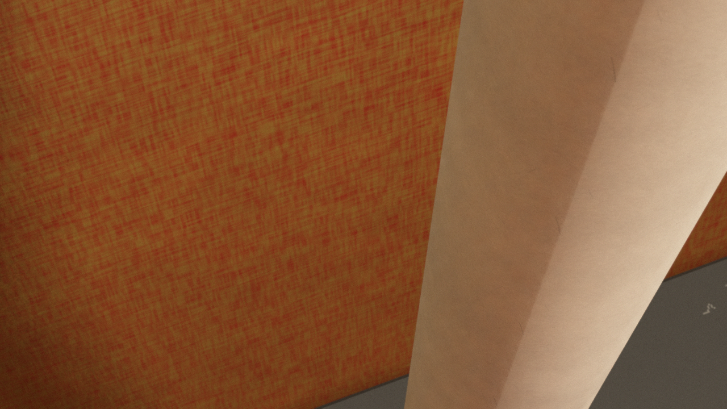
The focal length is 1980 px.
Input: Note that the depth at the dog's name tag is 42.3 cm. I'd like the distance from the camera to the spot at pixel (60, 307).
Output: Around 99.3 cm.
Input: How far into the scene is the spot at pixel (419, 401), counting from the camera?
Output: It's roughly 47 cm from the lens.
